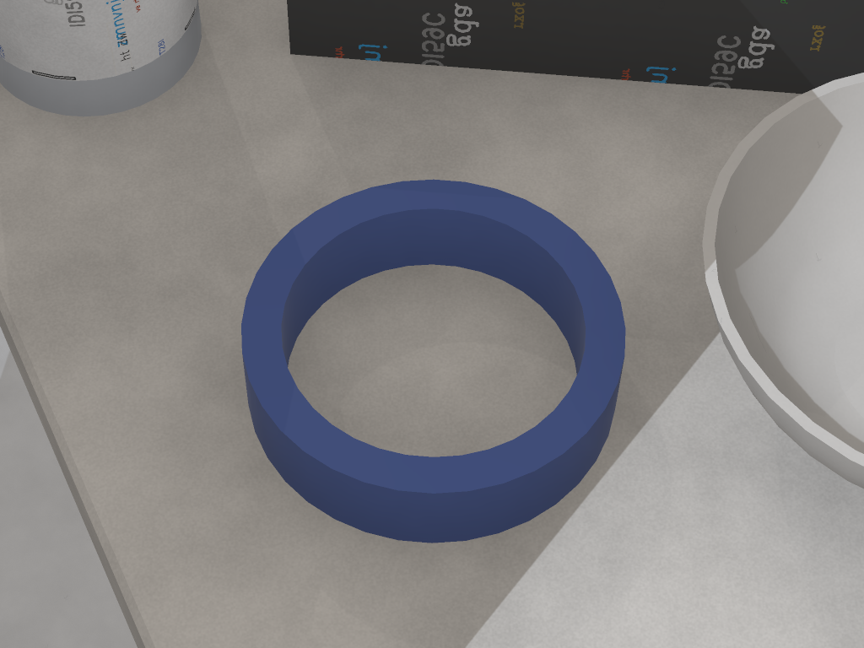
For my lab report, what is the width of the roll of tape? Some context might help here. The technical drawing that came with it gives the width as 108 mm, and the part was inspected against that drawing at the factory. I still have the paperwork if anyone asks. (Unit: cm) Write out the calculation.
Actual size: about 10.8 cm (given)
Answer: 10.8 cm
